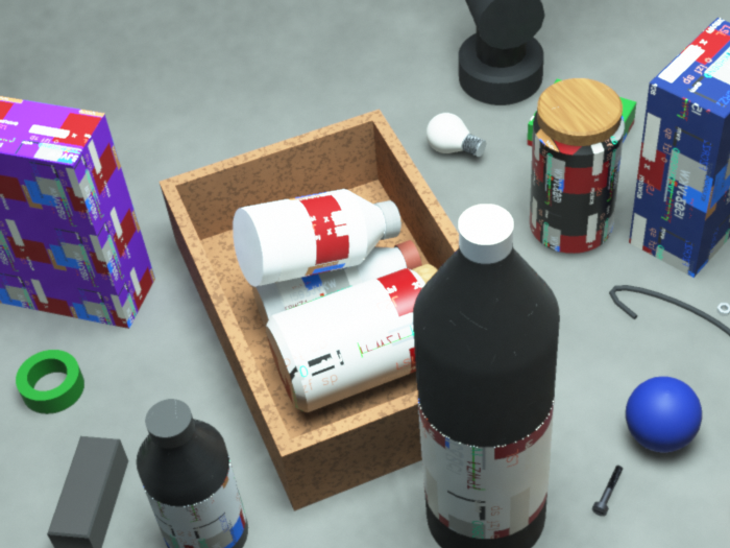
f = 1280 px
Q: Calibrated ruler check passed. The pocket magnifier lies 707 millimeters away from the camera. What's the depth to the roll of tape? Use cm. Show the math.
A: True span ≈ 4.8 cm
Edge pixels: (21, 396), (78, 367)
Apparent span = √((78 - 21)² + (396 - 367)²) = 64 px
Depth = focal length · true span / apparent span = 1280 · 4.8 / 64 = 96.0 cm
